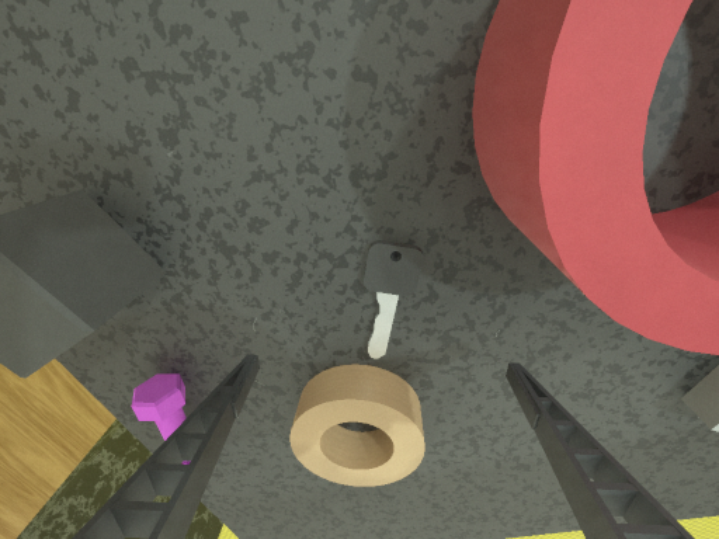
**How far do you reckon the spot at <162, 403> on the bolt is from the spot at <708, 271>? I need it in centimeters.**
18.4cm

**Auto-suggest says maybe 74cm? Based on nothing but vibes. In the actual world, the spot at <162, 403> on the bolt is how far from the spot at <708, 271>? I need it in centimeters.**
18.4cm

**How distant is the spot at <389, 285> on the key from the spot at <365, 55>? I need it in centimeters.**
7.3cm

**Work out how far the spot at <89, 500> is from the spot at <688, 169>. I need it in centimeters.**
189.3cm

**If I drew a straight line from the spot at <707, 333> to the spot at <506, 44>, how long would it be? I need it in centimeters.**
7.5cm

